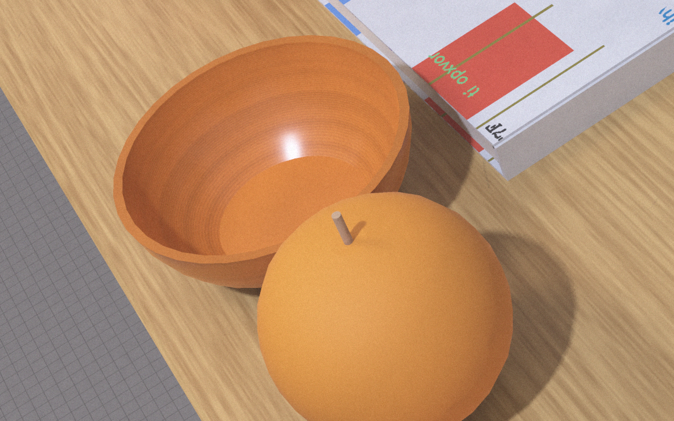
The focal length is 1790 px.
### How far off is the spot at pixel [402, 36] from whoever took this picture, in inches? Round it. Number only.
23

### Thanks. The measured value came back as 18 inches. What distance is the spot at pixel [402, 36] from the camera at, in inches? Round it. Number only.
18

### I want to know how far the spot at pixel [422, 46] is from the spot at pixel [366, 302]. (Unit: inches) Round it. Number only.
5

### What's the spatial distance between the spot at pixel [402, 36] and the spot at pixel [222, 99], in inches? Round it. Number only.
2

